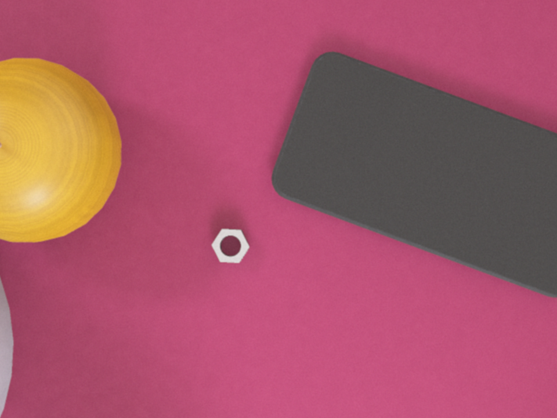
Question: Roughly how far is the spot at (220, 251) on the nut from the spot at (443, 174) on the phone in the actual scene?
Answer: roughly 0.116 m

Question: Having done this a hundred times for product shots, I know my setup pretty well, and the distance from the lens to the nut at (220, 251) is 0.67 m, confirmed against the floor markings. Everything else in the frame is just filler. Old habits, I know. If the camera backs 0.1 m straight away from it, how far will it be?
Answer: 0.77 m

